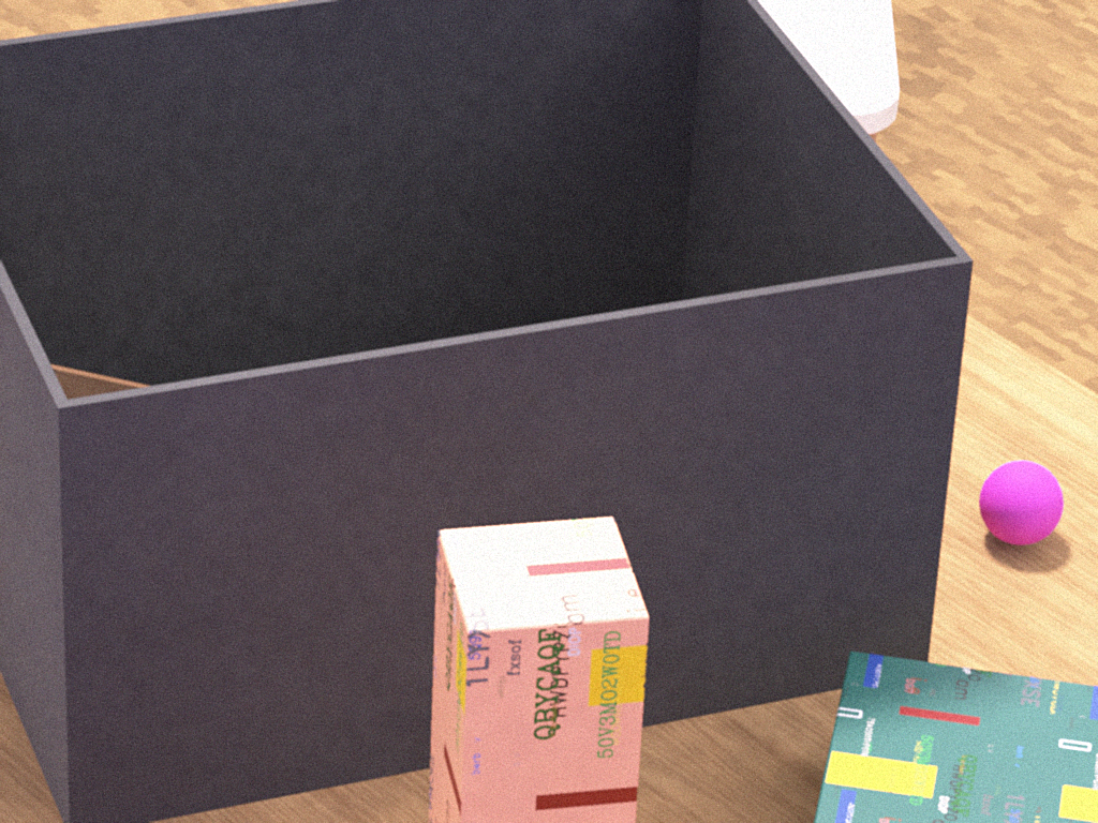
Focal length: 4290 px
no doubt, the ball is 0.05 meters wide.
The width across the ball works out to 0.05 meters.
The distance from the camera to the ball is 2.57 meters.
